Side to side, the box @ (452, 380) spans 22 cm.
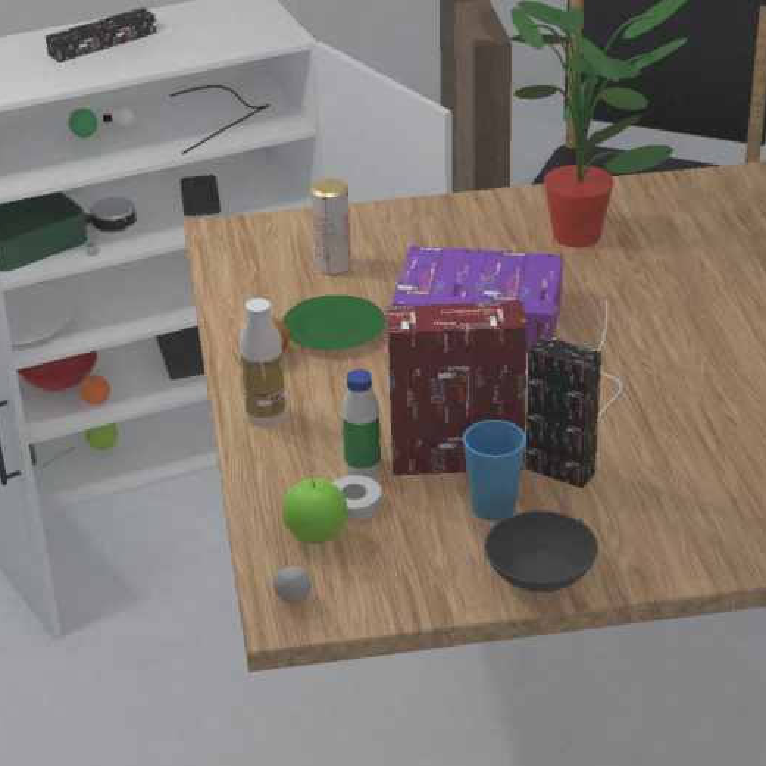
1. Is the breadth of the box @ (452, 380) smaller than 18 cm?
No
